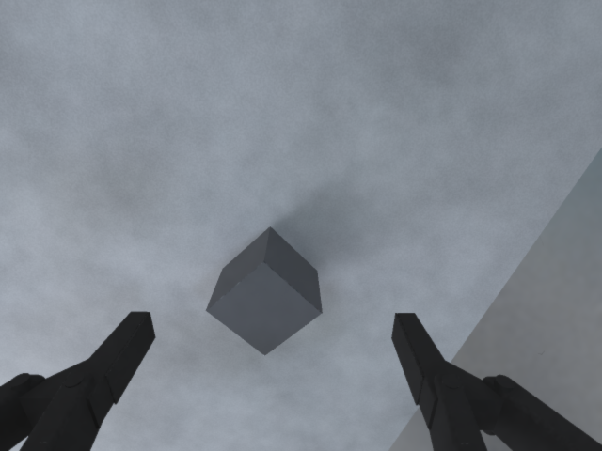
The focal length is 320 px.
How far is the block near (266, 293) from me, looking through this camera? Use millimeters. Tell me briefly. Looks like 132mm.
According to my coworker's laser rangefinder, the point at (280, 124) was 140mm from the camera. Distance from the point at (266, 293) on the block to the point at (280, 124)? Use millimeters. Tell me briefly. 73mm
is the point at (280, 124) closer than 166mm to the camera yes
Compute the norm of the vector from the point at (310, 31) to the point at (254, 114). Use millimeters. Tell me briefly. It comes to 39mm.
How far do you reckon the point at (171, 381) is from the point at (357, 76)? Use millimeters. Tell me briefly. 201mm
